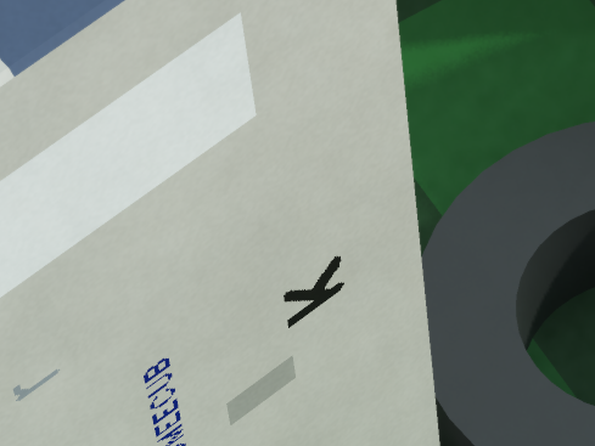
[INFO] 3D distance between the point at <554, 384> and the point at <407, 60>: 7 centimeters
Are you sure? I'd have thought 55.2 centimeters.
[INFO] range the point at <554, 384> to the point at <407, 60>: 7 centimeters
